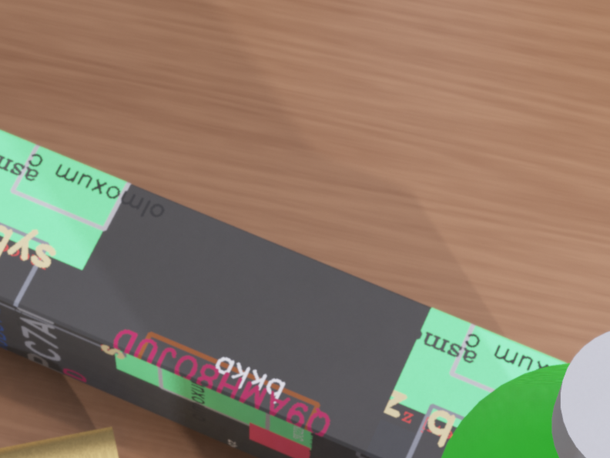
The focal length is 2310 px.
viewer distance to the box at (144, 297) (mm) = 605
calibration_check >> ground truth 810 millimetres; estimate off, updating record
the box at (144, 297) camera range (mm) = 810
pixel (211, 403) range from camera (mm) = 810
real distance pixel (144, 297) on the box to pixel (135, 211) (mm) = 33
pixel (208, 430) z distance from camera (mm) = 836
